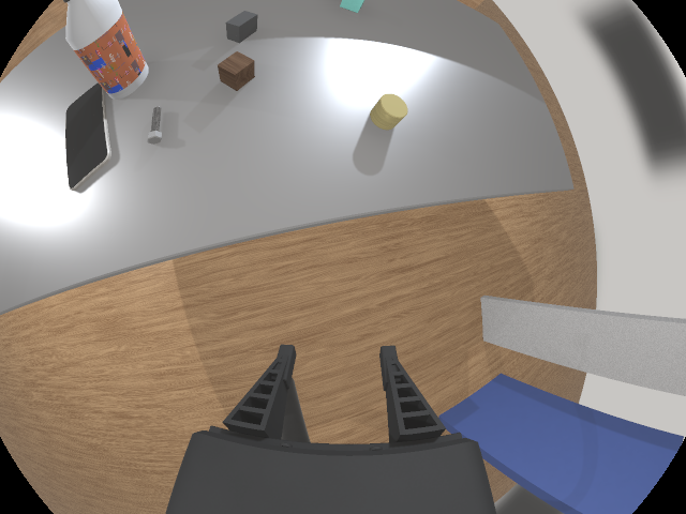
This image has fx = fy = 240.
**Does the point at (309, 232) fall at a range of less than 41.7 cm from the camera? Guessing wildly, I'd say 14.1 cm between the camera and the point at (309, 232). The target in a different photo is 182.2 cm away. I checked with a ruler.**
no

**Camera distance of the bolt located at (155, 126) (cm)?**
The camera is separated from the bolt located at (155, 126) by 17.3 cm.

